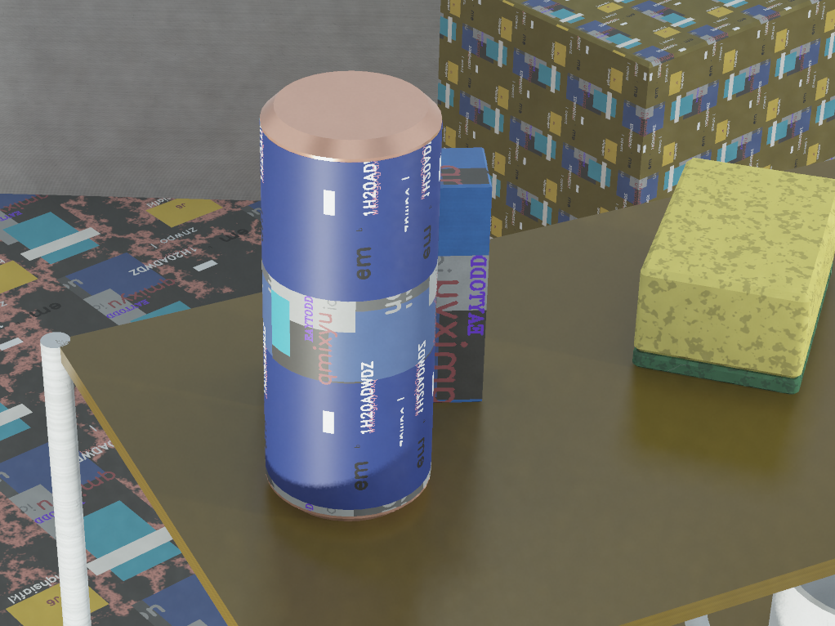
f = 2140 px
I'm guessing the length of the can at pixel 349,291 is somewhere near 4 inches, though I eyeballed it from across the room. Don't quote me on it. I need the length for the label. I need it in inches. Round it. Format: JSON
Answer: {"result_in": 5}
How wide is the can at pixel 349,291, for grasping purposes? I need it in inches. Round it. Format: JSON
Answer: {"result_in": 2}
